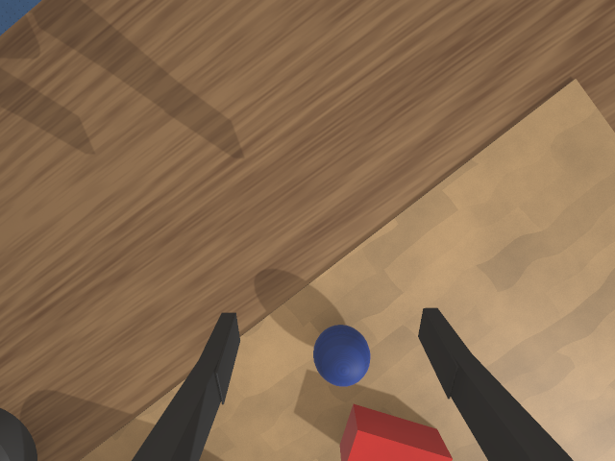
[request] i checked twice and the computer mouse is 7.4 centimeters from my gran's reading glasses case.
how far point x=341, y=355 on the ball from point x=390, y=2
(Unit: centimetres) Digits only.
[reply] 24.2
